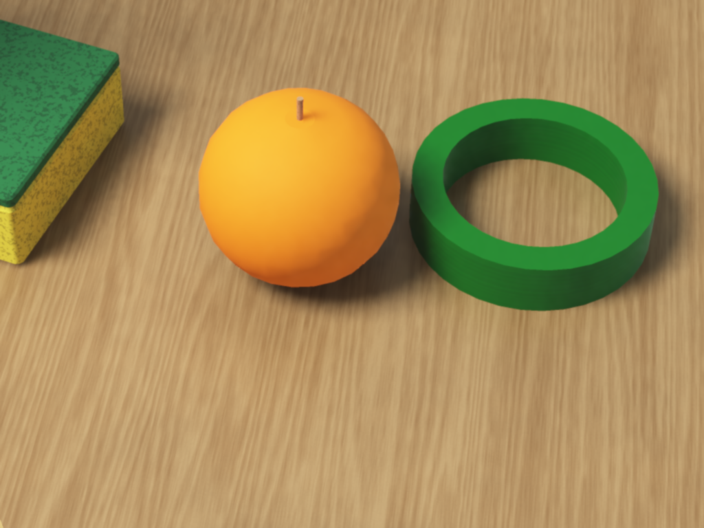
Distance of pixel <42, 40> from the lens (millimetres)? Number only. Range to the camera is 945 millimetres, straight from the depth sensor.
945
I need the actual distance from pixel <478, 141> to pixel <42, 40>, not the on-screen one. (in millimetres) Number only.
225
